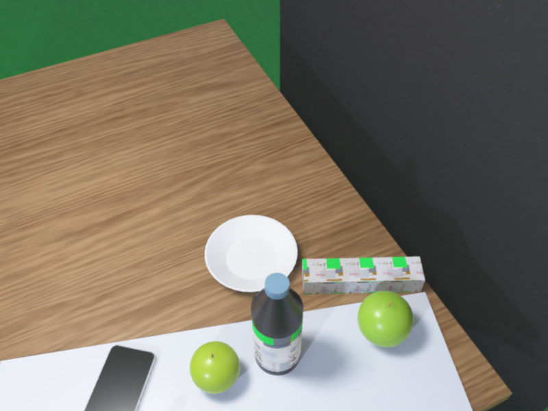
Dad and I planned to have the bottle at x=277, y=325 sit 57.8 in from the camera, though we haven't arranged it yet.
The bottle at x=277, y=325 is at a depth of 27.2 in.
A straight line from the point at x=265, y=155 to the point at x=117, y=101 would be 14.1 in long.
